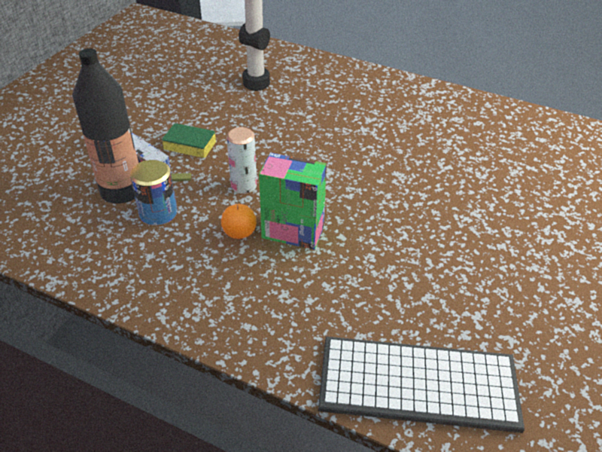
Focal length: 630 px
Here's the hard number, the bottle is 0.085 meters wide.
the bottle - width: 0.085 meters
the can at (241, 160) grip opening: 0.05 meters
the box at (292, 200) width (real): 0.117 meters
